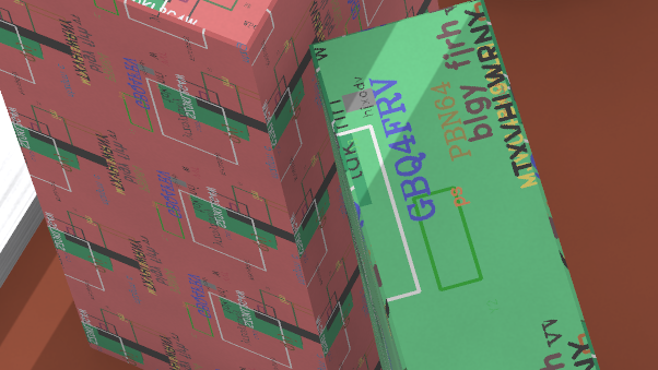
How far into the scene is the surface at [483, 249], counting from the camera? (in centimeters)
Approximately 92.1 cm
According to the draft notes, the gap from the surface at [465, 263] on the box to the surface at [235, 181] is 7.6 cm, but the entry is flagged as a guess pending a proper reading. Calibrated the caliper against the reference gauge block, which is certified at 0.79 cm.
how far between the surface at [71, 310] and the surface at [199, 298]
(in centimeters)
Approximately 7.7 cm
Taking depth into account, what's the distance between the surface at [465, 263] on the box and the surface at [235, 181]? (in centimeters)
Approximately 8.3 cm
